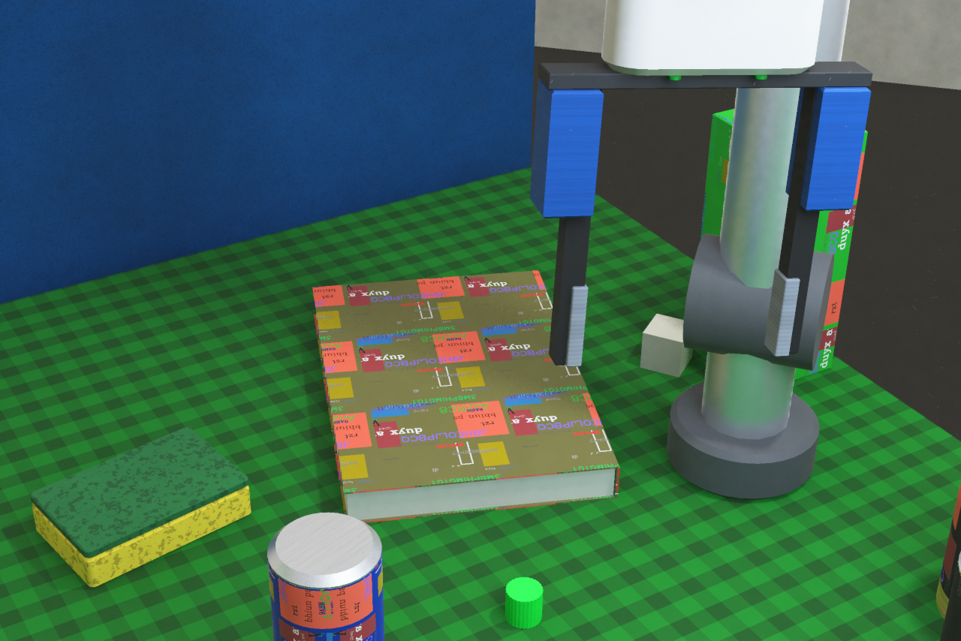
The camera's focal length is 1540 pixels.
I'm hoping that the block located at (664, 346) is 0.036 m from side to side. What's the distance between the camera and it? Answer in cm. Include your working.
Actual size: about 3.7 cm
Endpoints: (643, 339), (692, 351)
Size in the image = sqrt((692 - 643)^2 + (351 - 339)^2) = 50 px
Distance from the camera = focal length * actual size / size in the image = 1540 * 3.7 / 50 = 114.0 cm
